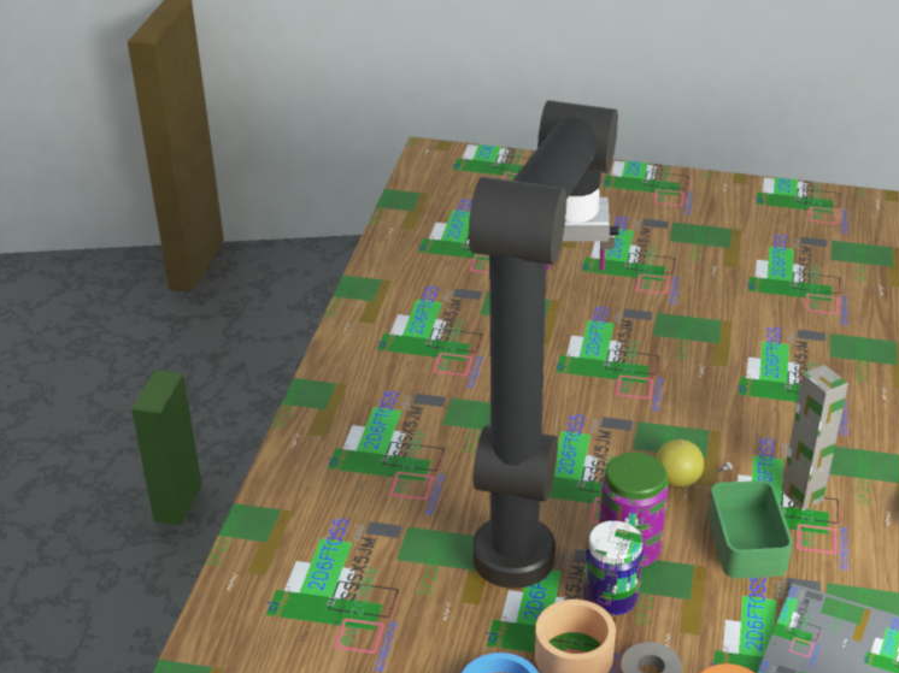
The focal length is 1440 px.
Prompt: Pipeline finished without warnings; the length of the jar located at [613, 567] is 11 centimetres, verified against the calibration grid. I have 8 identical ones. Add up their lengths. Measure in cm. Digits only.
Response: 88

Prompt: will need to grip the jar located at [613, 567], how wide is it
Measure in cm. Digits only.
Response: 6

